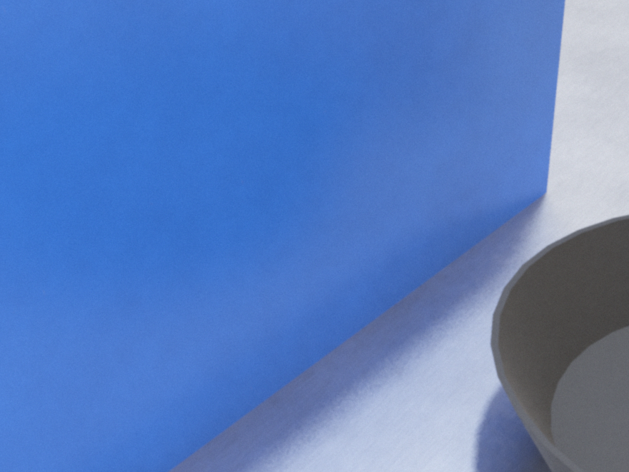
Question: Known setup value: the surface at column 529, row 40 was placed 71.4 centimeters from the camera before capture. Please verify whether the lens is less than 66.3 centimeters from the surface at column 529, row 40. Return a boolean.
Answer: False

